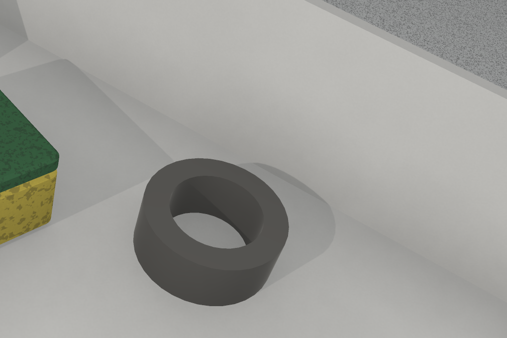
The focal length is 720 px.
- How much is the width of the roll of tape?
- About 46 mm.
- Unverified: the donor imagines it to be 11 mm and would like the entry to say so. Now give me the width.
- It's about 46 mm across.
